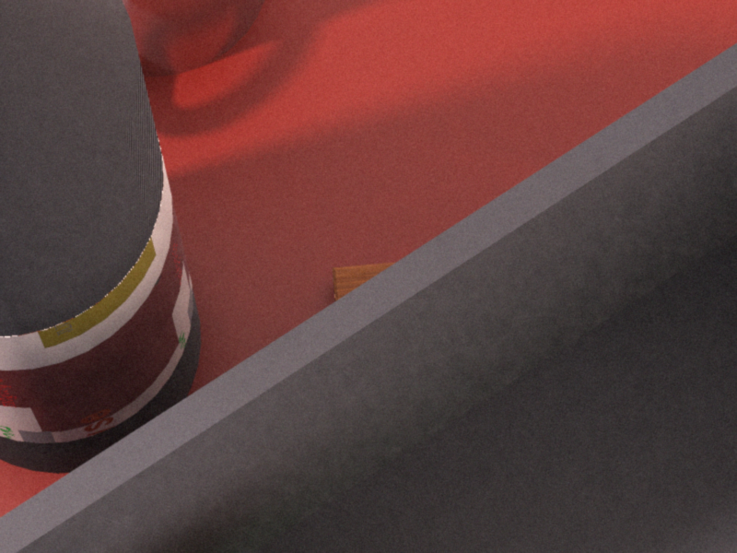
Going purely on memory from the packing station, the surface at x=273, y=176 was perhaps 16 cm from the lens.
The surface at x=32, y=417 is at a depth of 79.7 cm.
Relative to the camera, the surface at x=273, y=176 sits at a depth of 89.4 cm.
